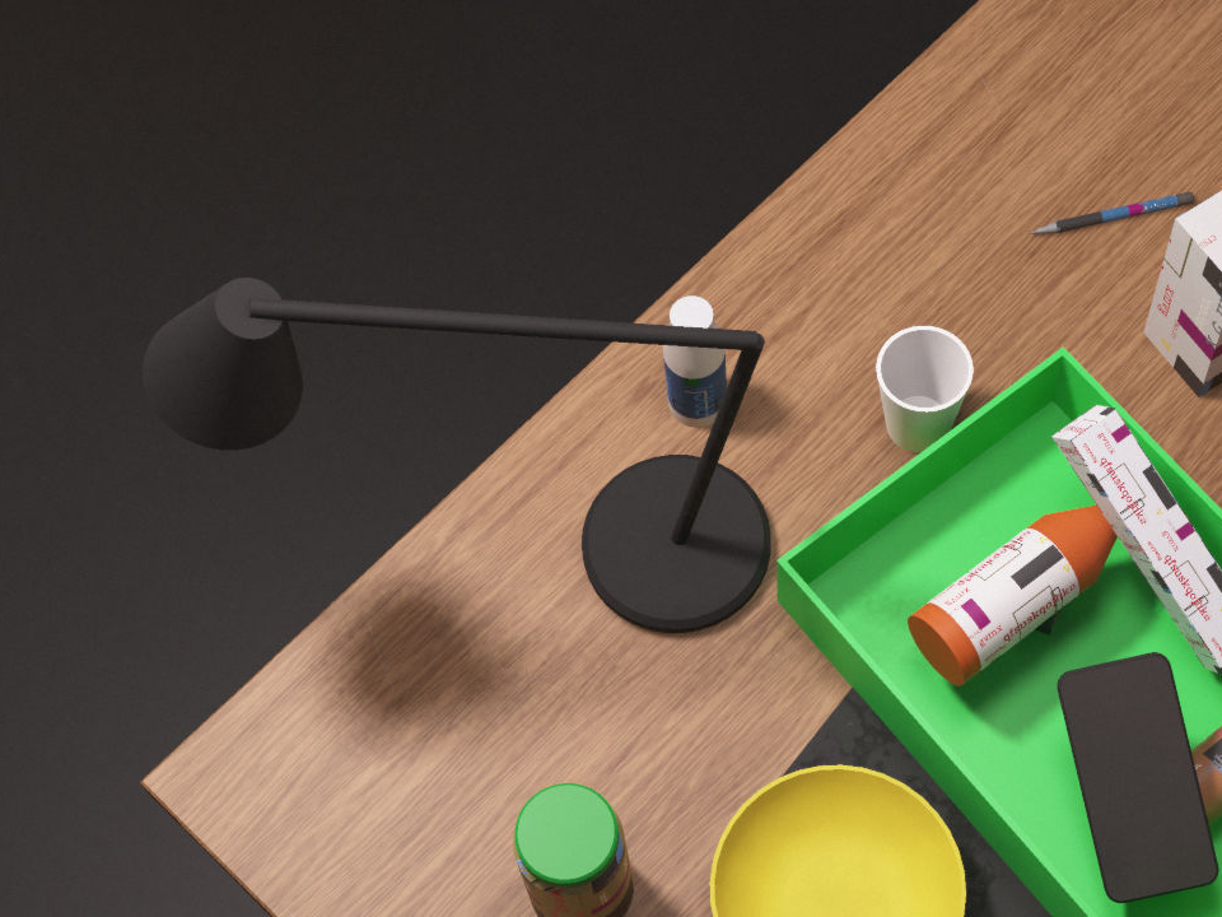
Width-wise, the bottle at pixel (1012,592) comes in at 0.06 meters.
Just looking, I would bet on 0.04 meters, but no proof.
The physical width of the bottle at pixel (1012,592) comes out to 0.06 meters.
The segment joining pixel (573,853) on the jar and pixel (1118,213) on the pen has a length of 0.67 meters.
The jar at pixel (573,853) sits 1.53 meters from the camera.
